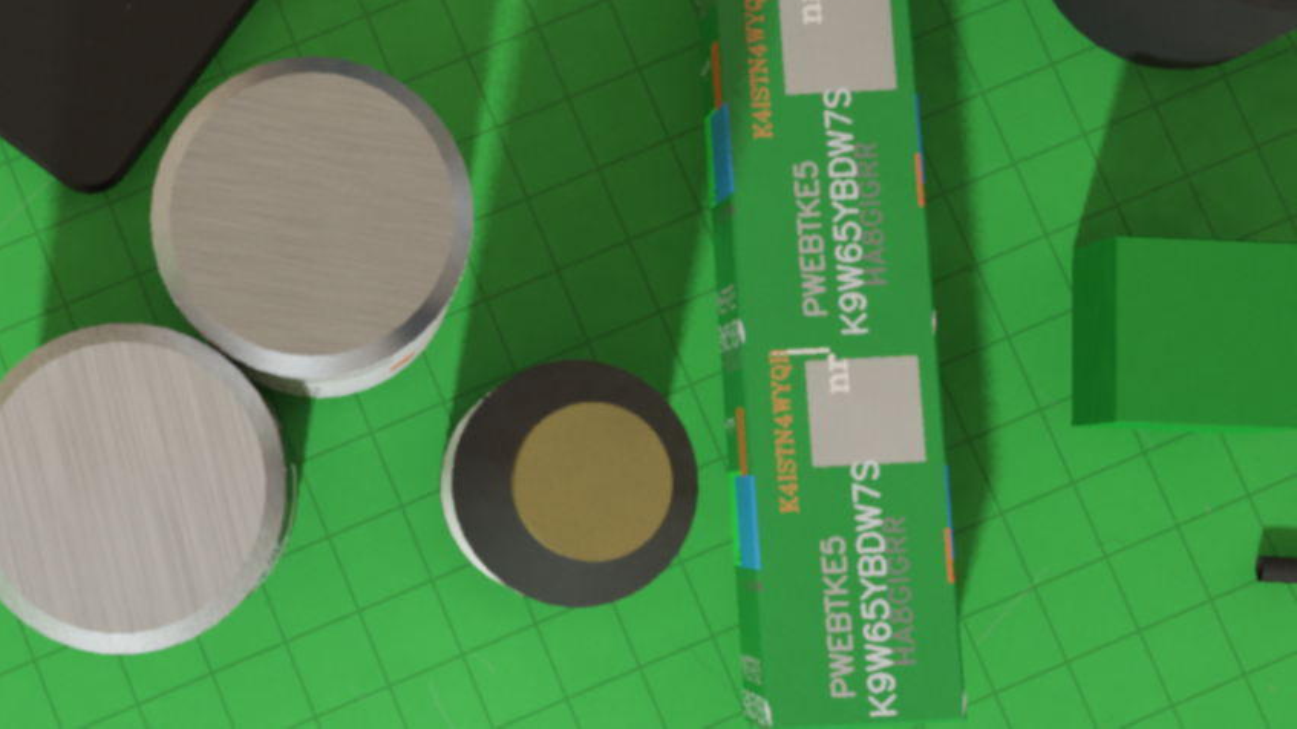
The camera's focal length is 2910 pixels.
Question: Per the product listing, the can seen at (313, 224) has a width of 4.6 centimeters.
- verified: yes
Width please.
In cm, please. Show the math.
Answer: Real size = 4.6 cm (from the question)
There's nothing to calculate: the width is 4.6 cm.
